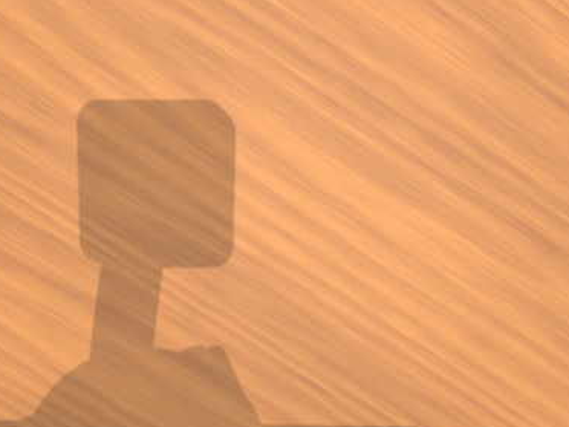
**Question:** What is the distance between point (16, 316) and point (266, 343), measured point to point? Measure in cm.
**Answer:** 8.1 cm.

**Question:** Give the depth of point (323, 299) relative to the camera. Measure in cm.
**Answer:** 19.4 cm.

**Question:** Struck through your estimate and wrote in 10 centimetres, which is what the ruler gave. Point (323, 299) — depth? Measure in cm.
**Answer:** 10 cm.

